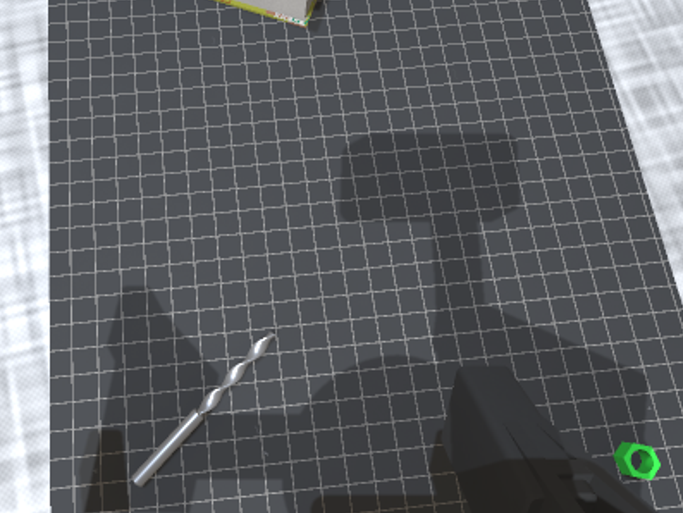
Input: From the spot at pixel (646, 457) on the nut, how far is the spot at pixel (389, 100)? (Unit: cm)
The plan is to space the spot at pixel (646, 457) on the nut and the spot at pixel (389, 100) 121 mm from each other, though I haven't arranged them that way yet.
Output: Approximately 14.4 cm.
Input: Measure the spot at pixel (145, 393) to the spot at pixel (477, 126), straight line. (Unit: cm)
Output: Approximately 15.1 cm.
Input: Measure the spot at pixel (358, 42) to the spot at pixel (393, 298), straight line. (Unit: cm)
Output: Approximately 10.1 cm.
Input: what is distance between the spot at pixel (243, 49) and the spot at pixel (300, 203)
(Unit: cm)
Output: Approximately 6.7 cm.
